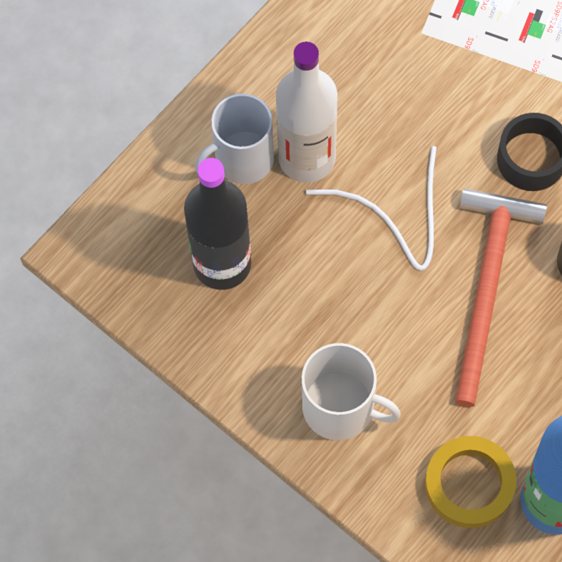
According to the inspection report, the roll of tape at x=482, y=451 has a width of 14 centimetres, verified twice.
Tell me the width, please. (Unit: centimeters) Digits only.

14

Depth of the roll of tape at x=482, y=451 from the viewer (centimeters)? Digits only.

312

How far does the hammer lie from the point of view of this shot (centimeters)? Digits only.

322

